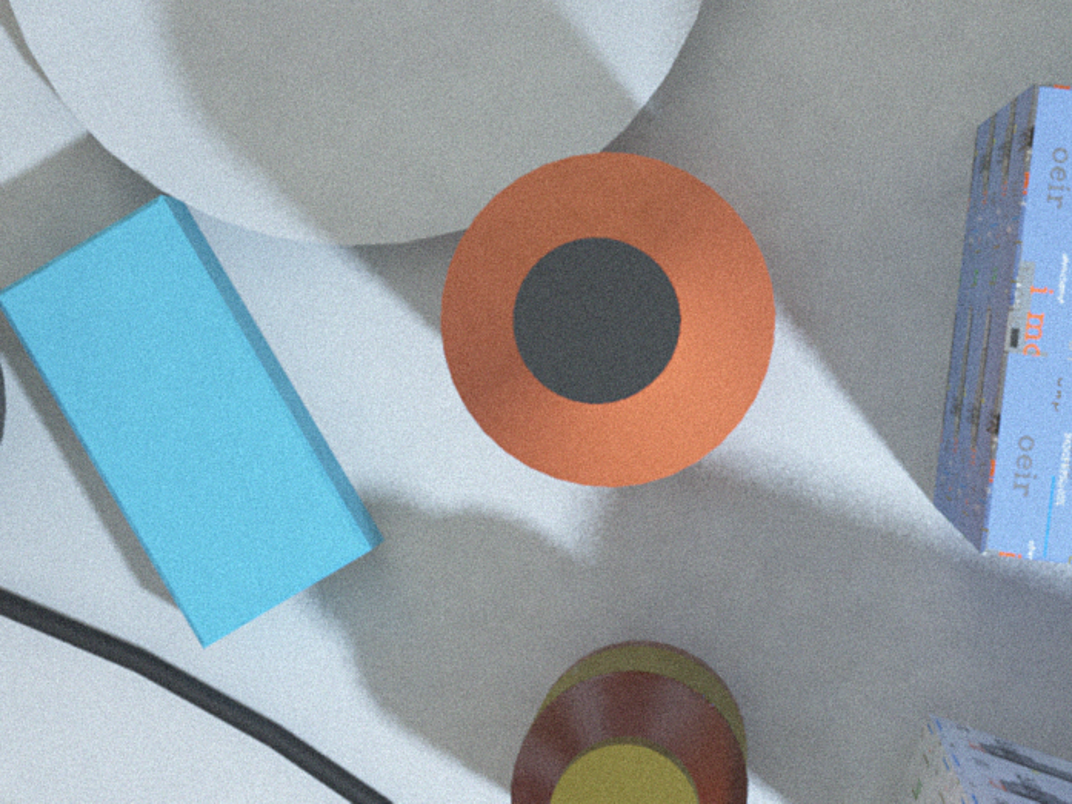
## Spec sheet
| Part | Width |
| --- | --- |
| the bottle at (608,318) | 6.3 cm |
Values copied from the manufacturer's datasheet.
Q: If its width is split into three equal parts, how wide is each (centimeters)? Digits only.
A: 2.1
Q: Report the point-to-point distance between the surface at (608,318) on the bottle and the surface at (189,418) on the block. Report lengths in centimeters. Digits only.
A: 17.5
